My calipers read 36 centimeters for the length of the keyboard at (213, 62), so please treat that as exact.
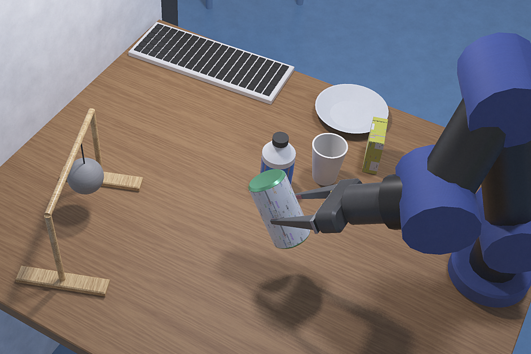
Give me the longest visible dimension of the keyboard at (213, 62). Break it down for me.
Real size: about 36.0 cm (from the question)
There's nothing to calculate: the length is 36.0 cm.
